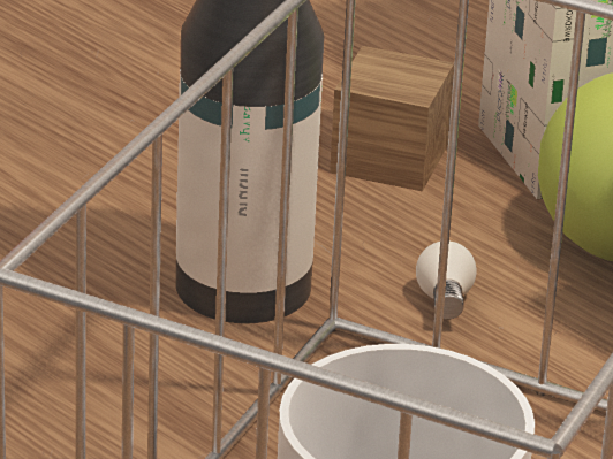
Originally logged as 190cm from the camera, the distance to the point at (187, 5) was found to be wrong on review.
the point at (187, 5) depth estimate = 137.8cm.
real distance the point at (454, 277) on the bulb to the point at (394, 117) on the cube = 10.4cm.
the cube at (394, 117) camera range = 122.7cm.
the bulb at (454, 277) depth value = 115.1cm.
